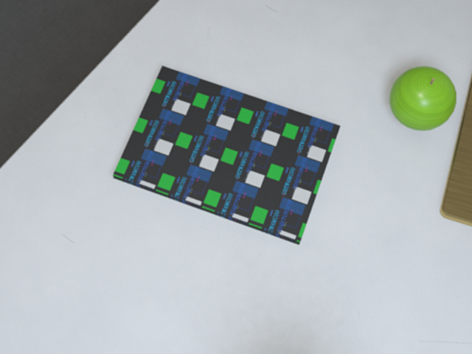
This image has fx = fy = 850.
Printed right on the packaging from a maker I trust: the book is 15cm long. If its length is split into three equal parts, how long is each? 5cm
